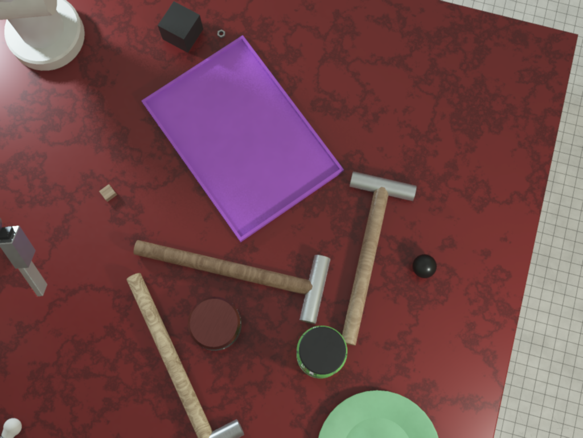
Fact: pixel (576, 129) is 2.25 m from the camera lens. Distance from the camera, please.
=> 2.25 m
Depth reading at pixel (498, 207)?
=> 1.46 m
